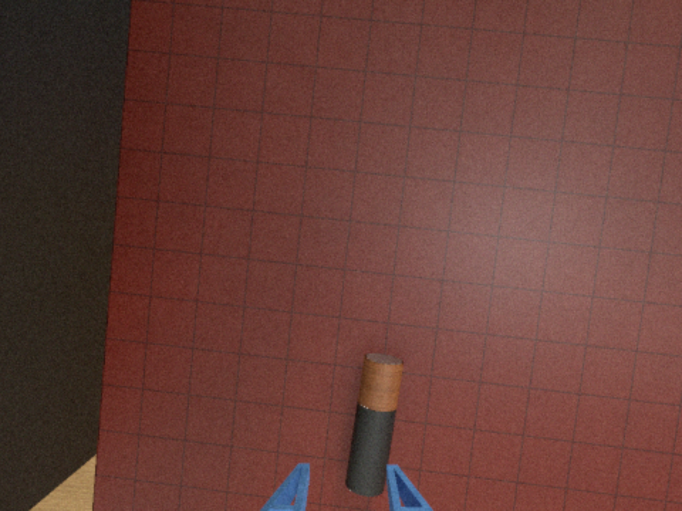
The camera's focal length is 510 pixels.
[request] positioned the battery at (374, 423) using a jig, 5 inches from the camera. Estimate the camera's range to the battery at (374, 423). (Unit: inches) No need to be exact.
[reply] 5 inches
